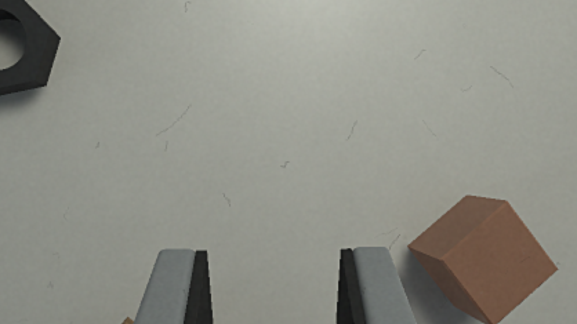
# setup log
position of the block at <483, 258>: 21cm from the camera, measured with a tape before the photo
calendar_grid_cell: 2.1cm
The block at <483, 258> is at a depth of 21cm.
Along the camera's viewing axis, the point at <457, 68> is 24.2cm out.
